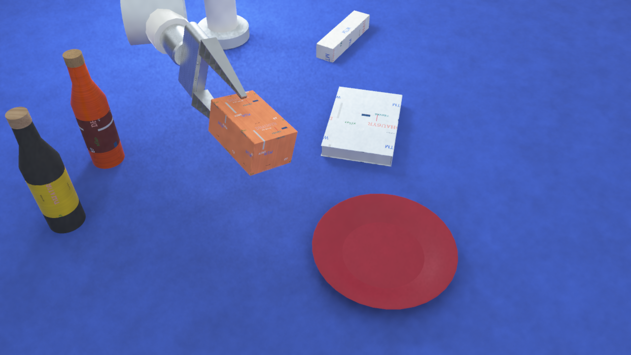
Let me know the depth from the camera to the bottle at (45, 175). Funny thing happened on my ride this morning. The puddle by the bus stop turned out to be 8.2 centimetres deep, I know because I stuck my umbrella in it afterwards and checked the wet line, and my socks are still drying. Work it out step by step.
Actual size ≈ 6.0 cm
Edge pixels: (24, 178), (61, 160)
Size in pixels = √((61 - 24)² + (178 - 160)²) = 41 px
Focal length ≈ 530 px
Distance = focal length × actual size / size in pixels = 530 × 6.0 / 41 = 77.6 cm
